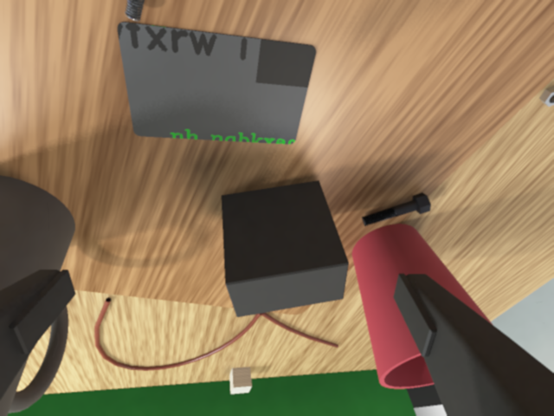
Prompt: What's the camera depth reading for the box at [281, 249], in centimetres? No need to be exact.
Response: 18 centimetres

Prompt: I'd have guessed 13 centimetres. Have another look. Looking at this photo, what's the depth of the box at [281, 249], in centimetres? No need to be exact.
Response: 18 centimetres

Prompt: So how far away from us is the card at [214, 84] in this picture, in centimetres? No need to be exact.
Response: 16 centimetres

